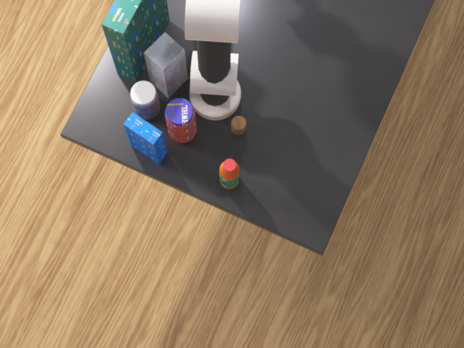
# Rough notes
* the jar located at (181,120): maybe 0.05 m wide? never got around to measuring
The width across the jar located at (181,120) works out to 0.07 m.
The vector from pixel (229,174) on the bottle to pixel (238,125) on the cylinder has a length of 0.17 m.
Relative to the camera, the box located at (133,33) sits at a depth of 2.05 m.
